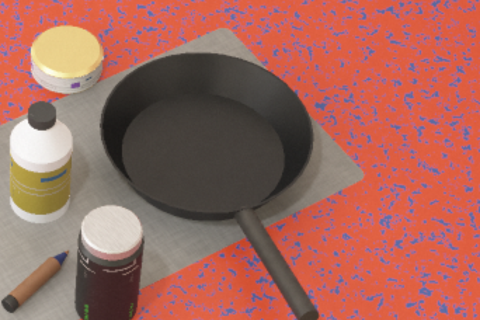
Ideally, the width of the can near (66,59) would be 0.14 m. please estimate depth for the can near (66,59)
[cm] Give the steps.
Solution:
Physical span ~ 8.2 cm
Opposite edges: (31, 59), (101, 59)
Span in pixels = 101 - 31 = 70 px
Focal length ~ 1630 px
Distance = focal length * physical span / span in pixels = 1630 * 8.2 / 70 = 190.9 cm
